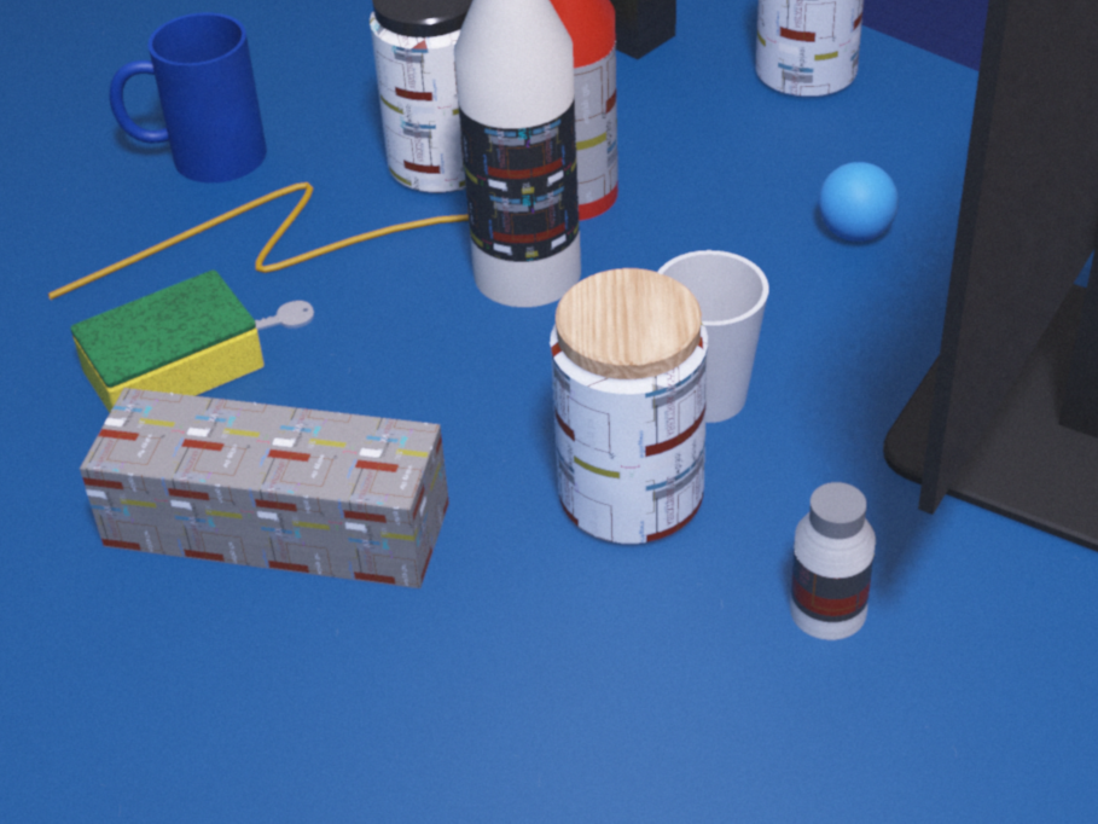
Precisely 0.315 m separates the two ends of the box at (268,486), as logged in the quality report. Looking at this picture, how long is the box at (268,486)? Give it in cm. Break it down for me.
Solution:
Actual size ≈ 31.5 cm (as stated)
No estimate is needed, so the answer is 31.5 cm.
